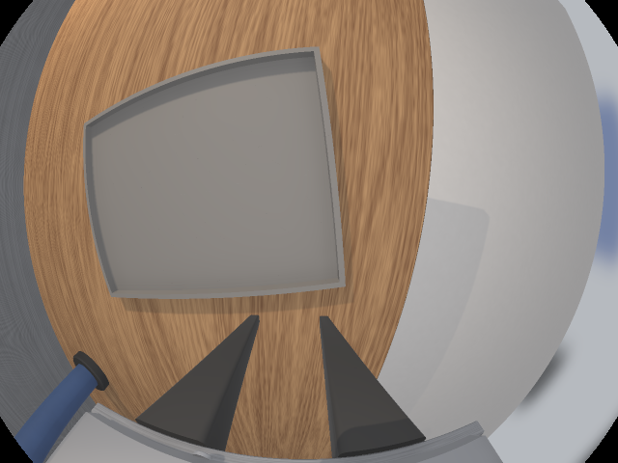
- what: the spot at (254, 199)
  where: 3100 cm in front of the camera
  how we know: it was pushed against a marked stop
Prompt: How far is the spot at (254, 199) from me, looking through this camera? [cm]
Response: About 17.5 cm, going by the photo. Is 3100 cm a typo?

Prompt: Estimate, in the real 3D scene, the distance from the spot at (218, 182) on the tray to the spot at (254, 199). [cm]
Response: 3.4 cm

